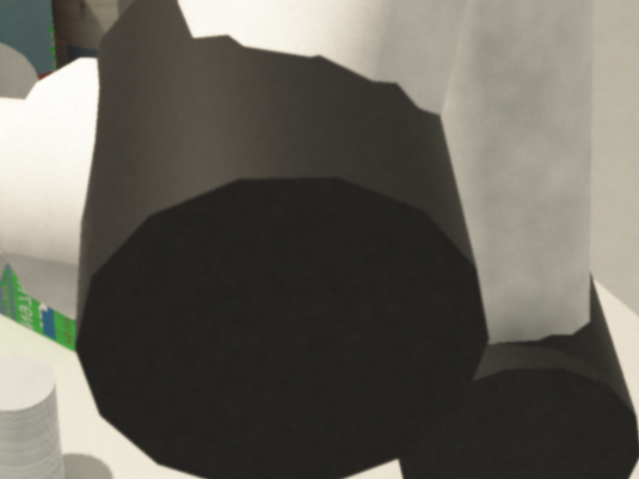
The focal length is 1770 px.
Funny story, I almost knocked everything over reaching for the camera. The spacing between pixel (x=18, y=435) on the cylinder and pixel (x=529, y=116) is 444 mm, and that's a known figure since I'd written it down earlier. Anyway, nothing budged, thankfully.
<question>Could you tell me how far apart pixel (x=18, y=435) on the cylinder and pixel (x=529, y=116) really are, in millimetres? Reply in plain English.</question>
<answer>That's given as 444 mm.</answer>
